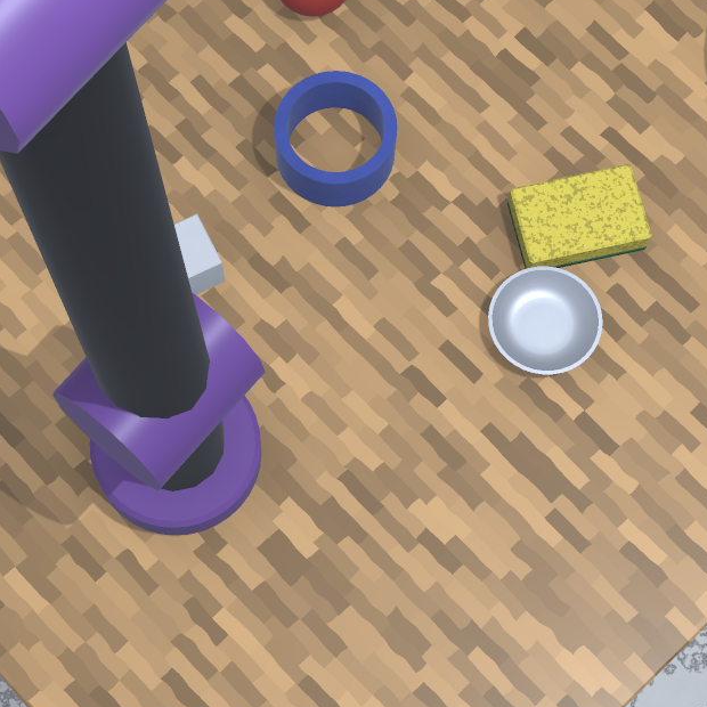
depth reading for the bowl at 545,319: 1.55m
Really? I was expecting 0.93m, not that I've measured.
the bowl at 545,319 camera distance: 1.55m
